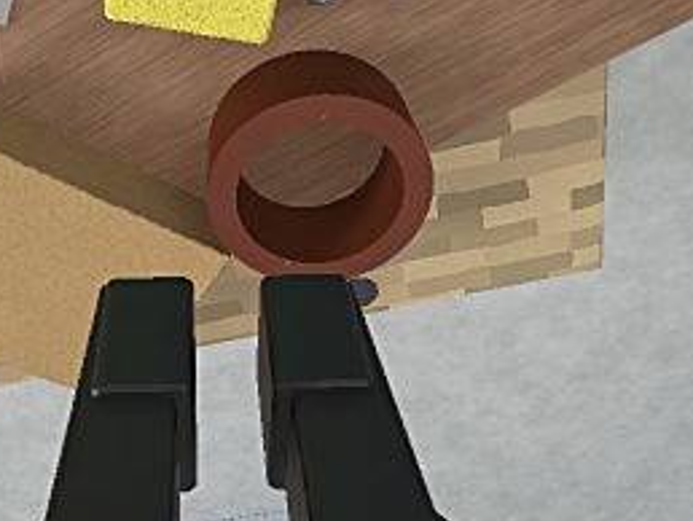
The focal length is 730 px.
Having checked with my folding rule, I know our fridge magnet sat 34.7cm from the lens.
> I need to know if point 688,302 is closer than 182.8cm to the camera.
Yes
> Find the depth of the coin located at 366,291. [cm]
43.7cm
